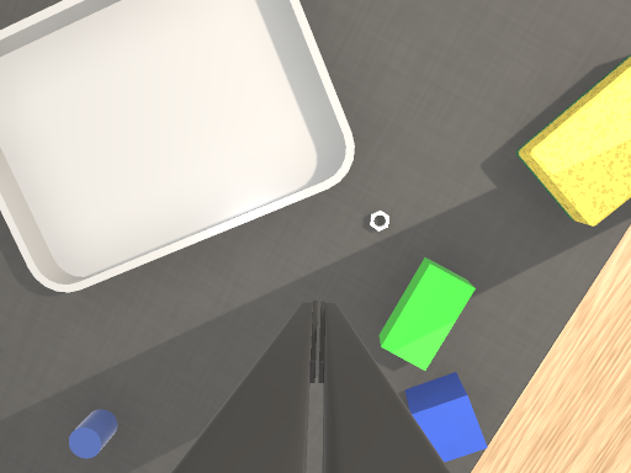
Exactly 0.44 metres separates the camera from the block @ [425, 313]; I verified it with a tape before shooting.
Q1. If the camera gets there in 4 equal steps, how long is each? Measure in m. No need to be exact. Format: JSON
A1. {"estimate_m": 0.11}

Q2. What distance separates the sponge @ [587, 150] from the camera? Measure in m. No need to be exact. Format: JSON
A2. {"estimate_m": 0.4}

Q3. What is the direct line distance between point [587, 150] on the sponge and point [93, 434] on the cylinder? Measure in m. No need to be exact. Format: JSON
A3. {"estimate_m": 0.45}

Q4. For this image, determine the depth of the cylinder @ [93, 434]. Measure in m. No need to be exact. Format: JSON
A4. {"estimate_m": 0.47}

